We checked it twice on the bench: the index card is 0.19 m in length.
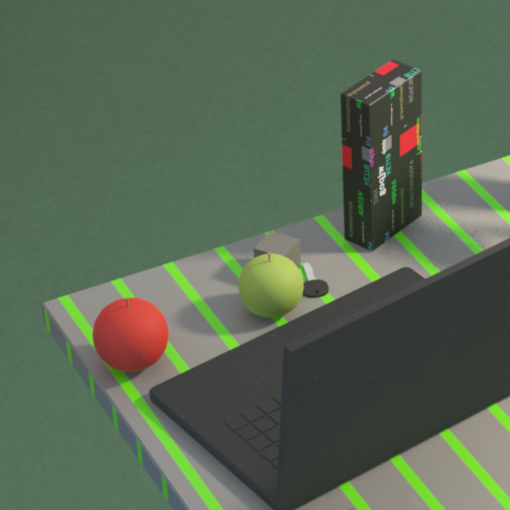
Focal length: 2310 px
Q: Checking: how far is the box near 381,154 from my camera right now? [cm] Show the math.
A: Actual span: about 19.1 cm
Edge pixels: (380, 67), (381, 244)
Apparent span = sqrt((381 - 380)^2 + (244 - 67)^2) = 177 px
Depth = focal length * actual span / apparent span = 2310 * 19.1 / 177 = 249.3 cm
